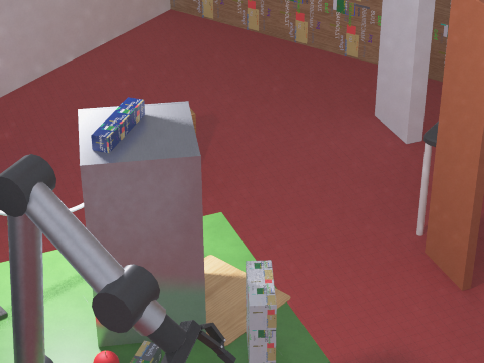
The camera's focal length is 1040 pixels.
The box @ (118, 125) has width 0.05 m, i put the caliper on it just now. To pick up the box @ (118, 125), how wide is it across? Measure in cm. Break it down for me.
Physical size = 5.0 cm (as stated)
No estimate is needed, so the answer is 5.0 cm.
